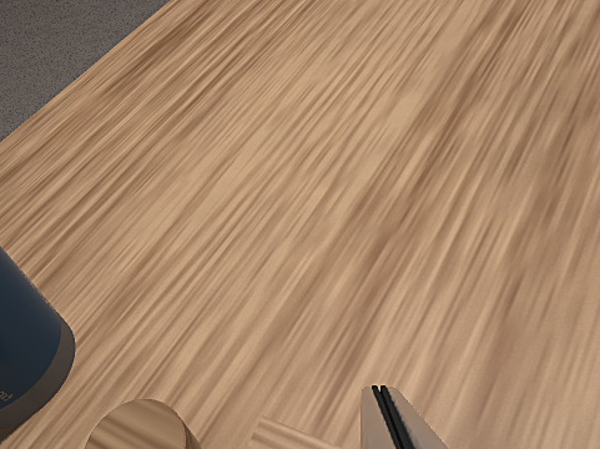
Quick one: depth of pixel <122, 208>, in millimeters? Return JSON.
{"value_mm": 318}
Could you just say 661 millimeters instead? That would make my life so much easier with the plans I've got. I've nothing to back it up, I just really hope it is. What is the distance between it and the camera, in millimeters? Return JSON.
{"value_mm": 318}
